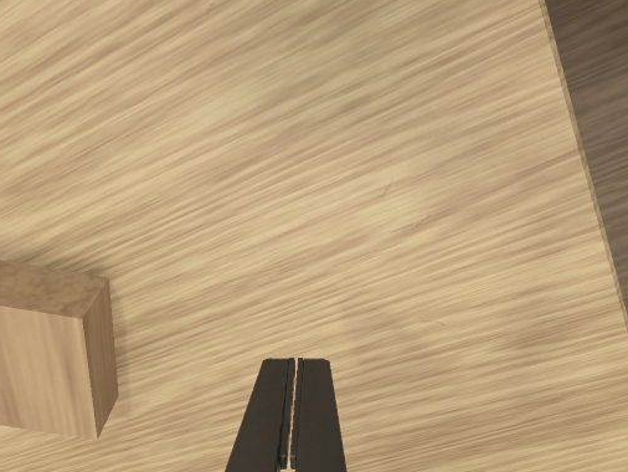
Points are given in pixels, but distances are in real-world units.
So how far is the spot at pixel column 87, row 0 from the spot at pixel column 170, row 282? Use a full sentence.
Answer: From the spot at pixel column 87, row 0 to the spot at pixel column 170, row 282 it is 4.2 inches.
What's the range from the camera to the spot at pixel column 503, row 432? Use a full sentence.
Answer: Seen from the camera, the spot at pixel column 503, row 432 lies at a depth of 10.1 inches.
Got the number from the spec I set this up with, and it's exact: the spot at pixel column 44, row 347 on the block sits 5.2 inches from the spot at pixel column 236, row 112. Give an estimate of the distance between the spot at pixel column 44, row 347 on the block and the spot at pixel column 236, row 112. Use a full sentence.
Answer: The spot at pixel column 44, row 347 on the block and the spot at pixel column 236, row 112 are 5.2 inches apart.
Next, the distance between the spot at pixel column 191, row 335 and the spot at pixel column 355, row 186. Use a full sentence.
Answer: The distance from the spot at pixel column 191, row 335 to the spot at pixel column 355, row 186 is 4.4 inches.
